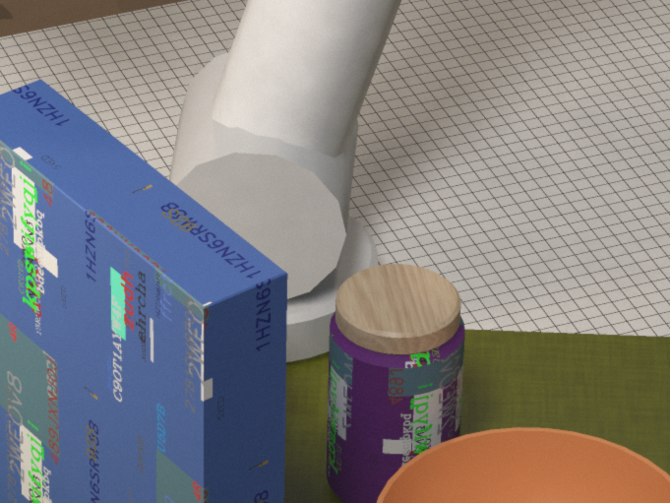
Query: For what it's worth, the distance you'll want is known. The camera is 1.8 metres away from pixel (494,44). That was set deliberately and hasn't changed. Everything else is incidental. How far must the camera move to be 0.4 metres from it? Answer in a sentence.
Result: That would be 1.4 metres.
